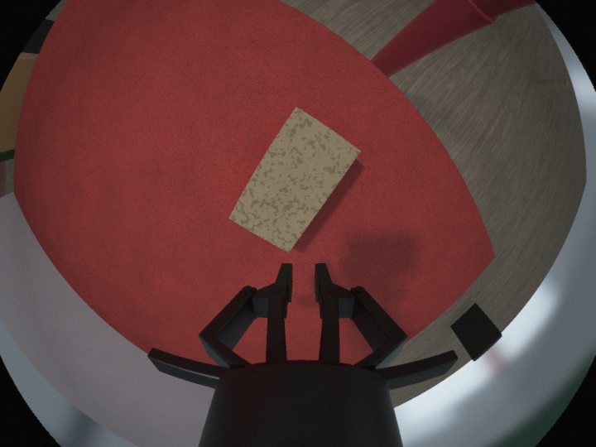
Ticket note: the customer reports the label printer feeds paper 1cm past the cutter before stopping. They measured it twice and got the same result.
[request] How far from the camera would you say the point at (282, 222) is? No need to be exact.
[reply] 18cm.
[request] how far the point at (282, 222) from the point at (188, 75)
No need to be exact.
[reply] 19cm.
